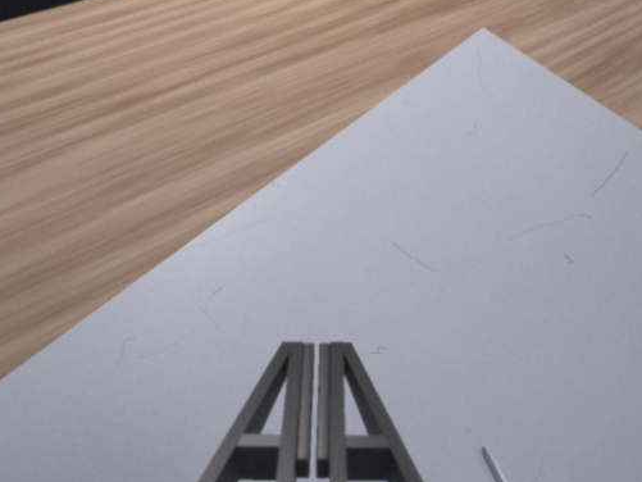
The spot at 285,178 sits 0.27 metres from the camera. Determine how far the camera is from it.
0.27 metres.
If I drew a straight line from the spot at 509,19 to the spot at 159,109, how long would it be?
About 0.211 metres.
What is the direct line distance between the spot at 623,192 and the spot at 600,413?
About 0.117 metres.
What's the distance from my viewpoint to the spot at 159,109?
About 0.281 metres.
